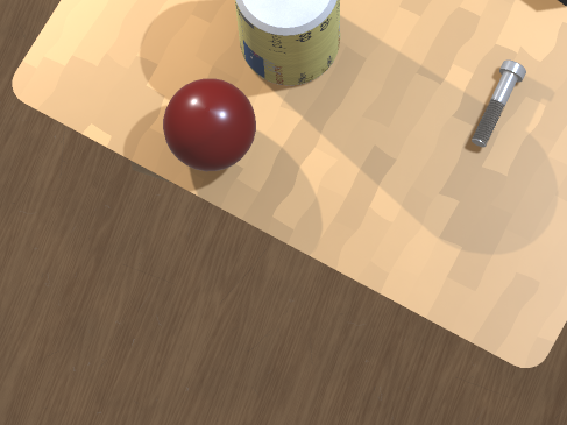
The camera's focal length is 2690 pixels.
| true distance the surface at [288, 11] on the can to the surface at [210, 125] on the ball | 0.1m |
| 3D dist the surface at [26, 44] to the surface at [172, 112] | 0.84m |
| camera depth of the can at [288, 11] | 1.87m |
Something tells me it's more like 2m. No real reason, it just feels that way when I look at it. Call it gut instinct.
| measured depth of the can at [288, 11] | 1.87m |
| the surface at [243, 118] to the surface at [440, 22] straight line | 0.18m |
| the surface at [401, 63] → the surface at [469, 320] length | 0.2m |
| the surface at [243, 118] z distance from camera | 1.9m |
